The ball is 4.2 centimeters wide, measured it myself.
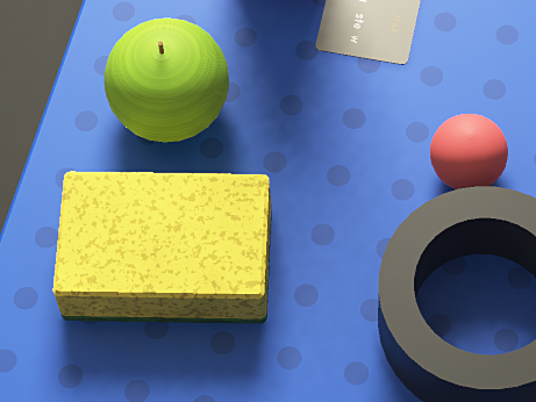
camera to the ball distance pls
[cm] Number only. 112
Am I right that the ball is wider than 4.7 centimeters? no
